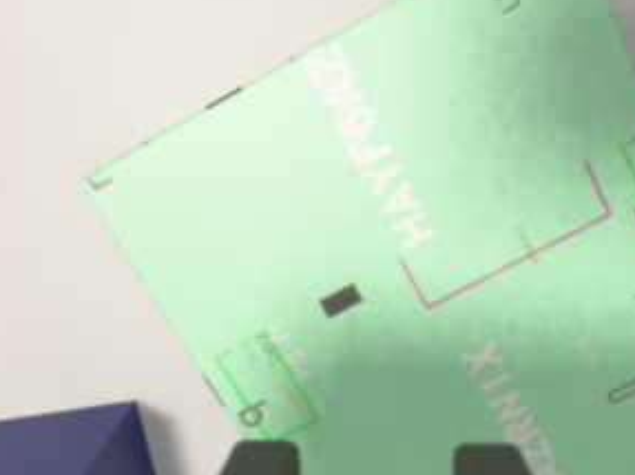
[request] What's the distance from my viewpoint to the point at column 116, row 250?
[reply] 0.177 meters
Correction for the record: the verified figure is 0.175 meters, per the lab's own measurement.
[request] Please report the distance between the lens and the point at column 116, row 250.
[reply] 0.175 meters
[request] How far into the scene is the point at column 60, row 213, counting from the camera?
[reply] 0.174 meters
